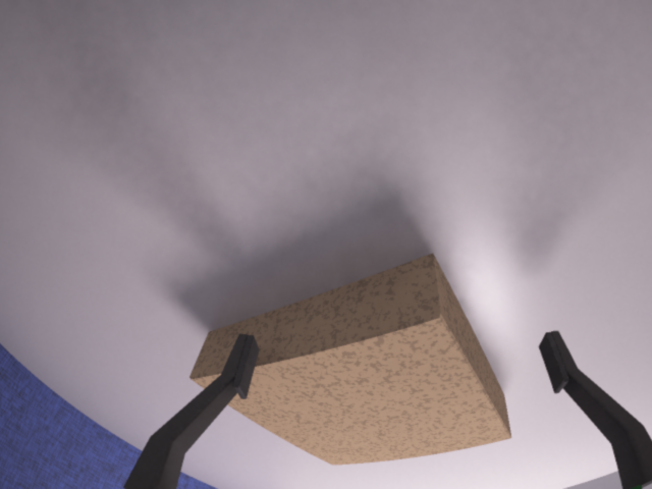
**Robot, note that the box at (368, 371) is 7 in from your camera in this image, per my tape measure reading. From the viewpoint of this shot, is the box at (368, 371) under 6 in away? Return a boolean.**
false

